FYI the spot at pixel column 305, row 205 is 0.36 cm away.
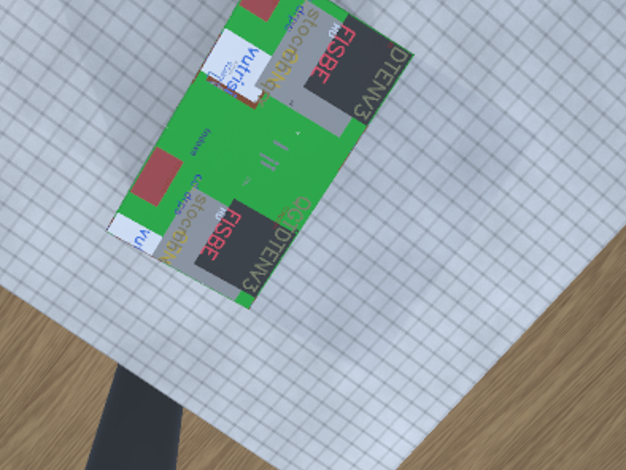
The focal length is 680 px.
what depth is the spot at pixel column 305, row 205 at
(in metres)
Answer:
About 0.363m, going by the photo. Is 0.36 cm a typo?
